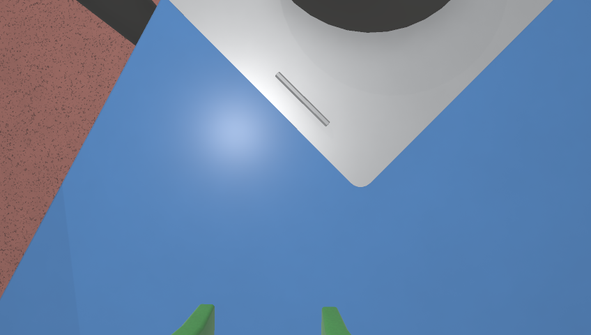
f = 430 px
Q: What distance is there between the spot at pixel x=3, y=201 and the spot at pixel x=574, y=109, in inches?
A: 59.1 inches
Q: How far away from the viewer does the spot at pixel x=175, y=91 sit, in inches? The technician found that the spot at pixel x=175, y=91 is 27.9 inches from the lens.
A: 27.9 inches
